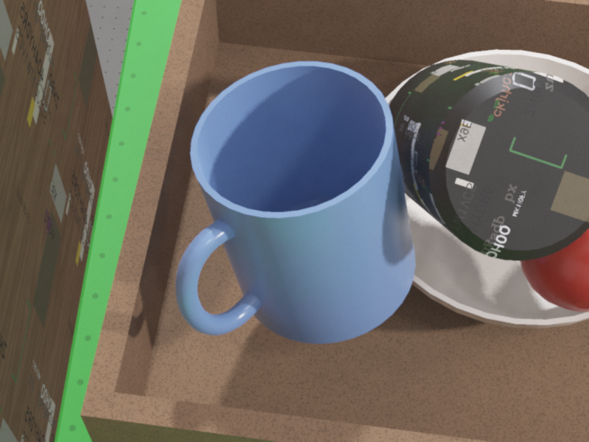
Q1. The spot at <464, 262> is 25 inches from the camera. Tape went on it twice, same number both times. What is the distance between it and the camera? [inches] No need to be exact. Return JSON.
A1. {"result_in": 25}

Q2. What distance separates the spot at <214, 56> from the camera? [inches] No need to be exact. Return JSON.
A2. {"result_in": 28}

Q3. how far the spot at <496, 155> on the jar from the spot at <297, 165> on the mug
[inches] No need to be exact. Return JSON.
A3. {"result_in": 5}

